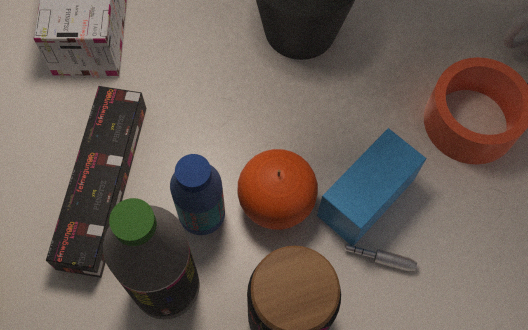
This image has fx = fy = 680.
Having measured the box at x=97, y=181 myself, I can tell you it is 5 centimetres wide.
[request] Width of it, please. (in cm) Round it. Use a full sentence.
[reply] The width across the box at x=97, y=181 works out to 5 centimetres.
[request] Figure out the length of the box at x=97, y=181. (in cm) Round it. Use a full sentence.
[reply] The overall length of the box at x=97, y=181 works out to 18 centimetres.
